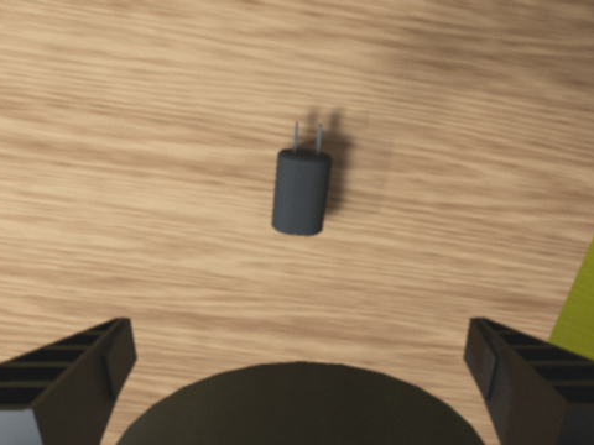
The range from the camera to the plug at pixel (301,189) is 9.4 inches.
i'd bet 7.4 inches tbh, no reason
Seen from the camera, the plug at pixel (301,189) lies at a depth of 9.4 inches.
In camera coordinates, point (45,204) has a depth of 10.4 inches.
